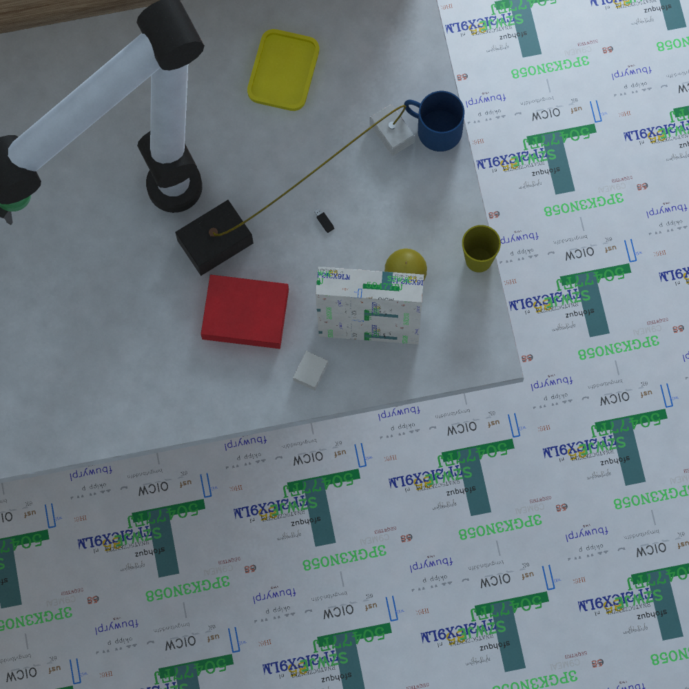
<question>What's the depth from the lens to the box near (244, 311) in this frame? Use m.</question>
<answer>4.14</answer>
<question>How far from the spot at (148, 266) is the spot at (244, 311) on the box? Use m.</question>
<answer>0.23</answer>
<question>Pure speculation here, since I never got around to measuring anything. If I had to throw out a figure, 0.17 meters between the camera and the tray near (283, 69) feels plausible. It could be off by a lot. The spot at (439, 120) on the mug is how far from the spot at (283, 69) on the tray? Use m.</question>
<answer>0.34</answer>
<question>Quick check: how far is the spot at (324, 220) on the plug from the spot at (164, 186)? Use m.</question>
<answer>0.34</answer>
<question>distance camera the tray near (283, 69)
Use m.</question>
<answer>4.33</answer>
